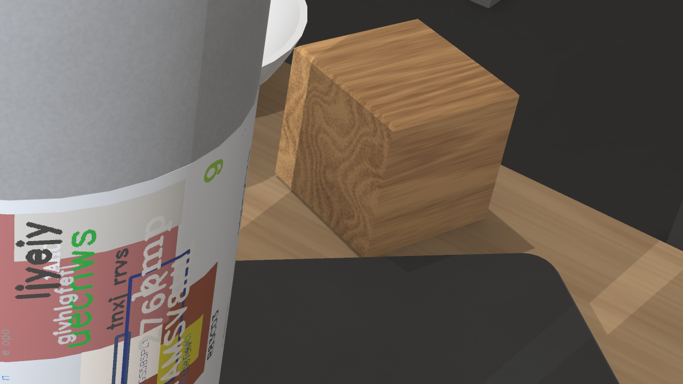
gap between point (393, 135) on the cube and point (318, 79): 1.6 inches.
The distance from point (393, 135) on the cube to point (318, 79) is 1.6 inches.
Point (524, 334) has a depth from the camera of 16.2 inches.
